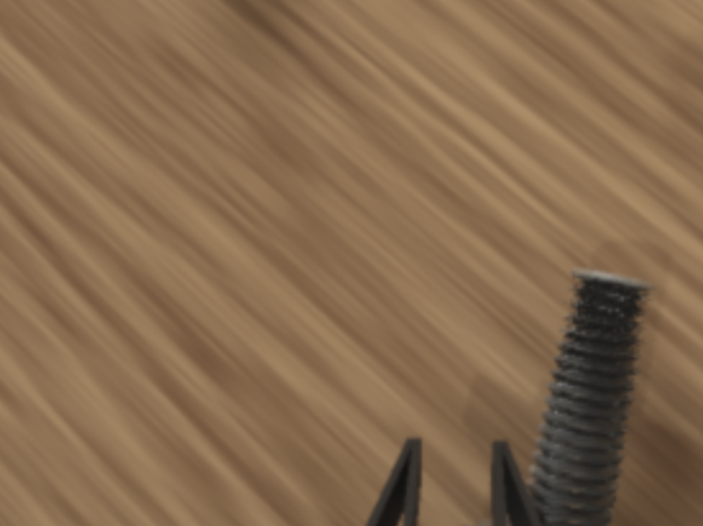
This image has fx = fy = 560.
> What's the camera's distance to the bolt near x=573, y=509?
It's roughly 0.108 meters from the lens.
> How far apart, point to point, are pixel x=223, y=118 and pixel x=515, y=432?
Somewhere around 0.124 meters.
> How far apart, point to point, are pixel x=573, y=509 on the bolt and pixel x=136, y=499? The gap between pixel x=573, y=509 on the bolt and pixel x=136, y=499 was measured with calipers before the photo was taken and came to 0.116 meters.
The stated value is 0.116 meters.
